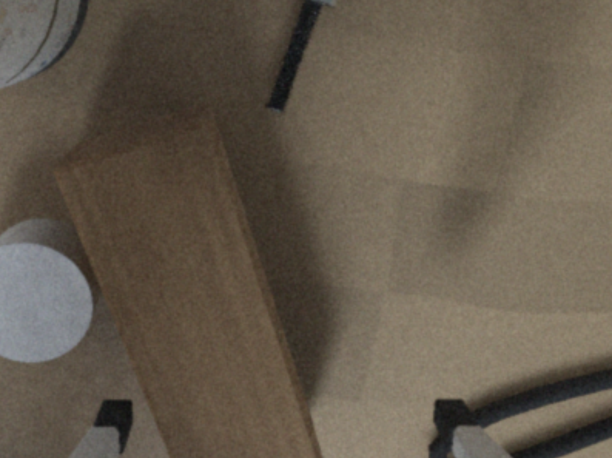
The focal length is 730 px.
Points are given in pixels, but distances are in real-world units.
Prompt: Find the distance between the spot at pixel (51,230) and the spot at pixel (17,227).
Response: 1cm

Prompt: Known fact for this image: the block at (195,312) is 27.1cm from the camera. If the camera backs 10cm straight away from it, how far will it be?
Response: 37.1cm

